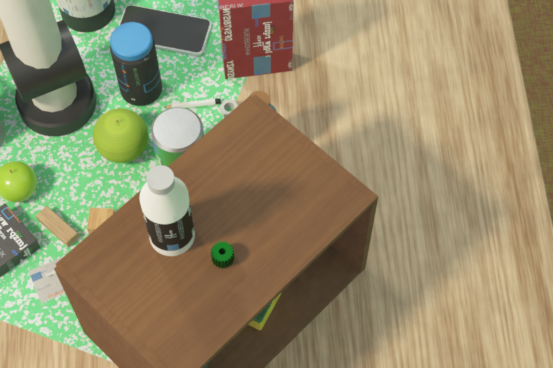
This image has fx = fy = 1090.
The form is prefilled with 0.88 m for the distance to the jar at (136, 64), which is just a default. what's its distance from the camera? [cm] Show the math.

True span: about 6.5 cm
Endpoints: (114, 69), (157, 58)
Span in the image = sqrt((157 - 114)^2 + (69 - 58)^2) = 44 px
Depth = focal length * true span / span in the image = 1090 * 6.5 / 44 = 161.0 cm
